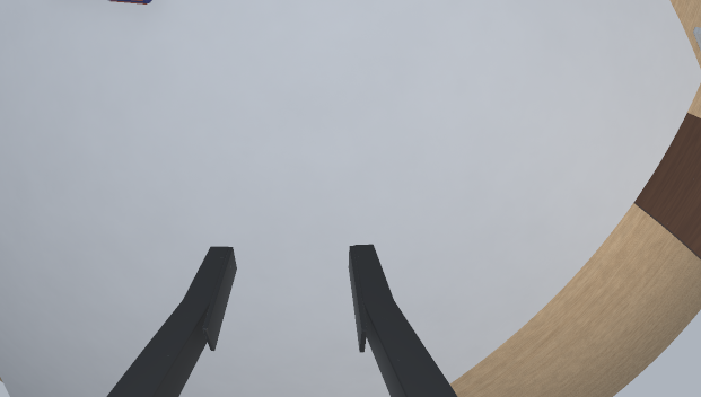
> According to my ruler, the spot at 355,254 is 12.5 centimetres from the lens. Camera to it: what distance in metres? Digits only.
0.125
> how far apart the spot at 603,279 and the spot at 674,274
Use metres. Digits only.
1.037
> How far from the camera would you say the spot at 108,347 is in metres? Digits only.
0.439
